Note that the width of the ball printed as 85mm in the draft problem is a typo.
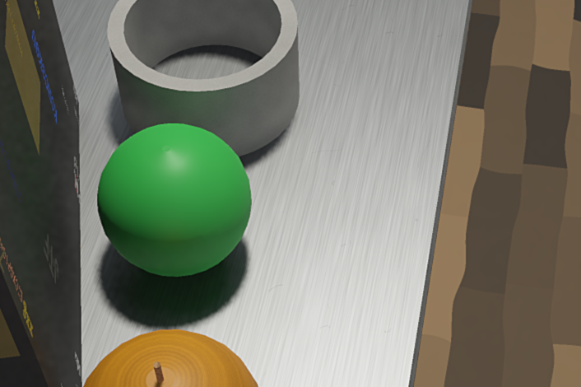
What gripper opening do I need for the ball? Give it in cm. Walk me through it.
Depth ≈ 45.9 cm
Edge pixels: (97, 200), (251, 200)
Apparent span = 251 − 97 = 154 px
Focal length ≈ 1080 px
Physical span = depth × apparent span ÷ focal length = 45.9 × 154 ÷ 1080 = 6.5 cm
